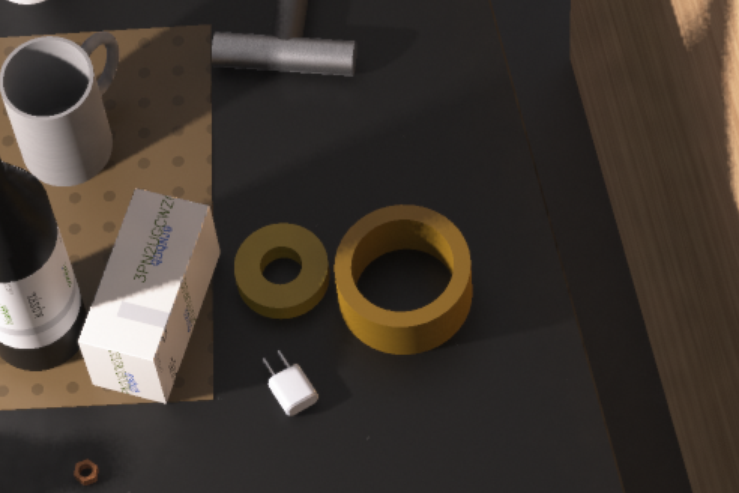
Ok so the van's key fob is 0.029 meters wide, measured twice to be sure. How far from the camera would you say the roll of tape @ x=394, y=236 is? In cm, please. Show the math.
Actual size ≈ 10.0 cm
Edge pixels: (335, 279), (470, 279)
Size in pixels = 470 - 335 = 135 px
Focal length ≈ 2980 px
Depth = focal length · actual size / size in pixels = 2980 · 10.0 / 135 = 220.7 cm
